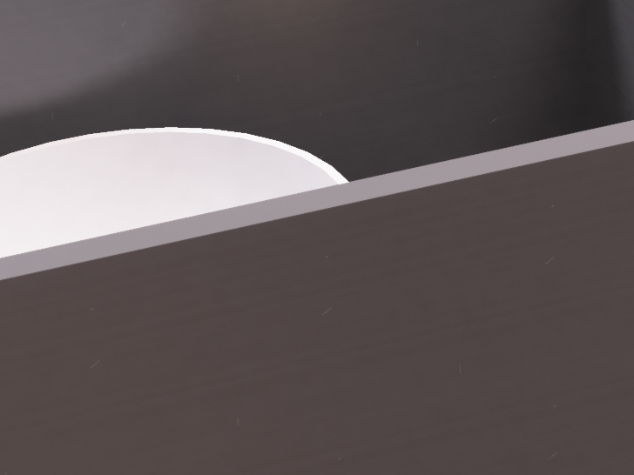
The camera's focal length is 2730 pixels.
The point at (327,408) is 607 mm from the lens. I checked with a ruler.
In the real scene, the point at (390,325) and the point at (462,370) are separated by 23 mm, point to point.
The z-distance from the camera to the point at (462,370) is 615 mm.
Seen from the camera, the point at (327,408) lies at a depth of 607 mm.
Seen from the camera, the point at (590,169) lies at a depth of 601 mm.
